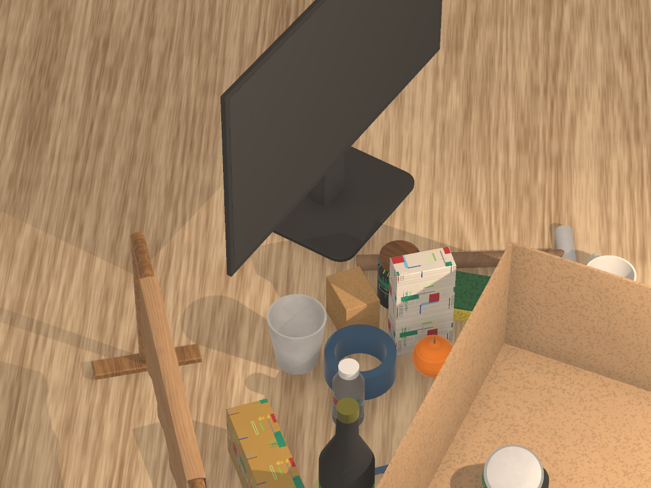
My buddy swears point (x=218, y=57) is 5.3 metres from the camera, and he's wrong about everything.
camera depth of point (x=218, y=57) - 4.37 metres
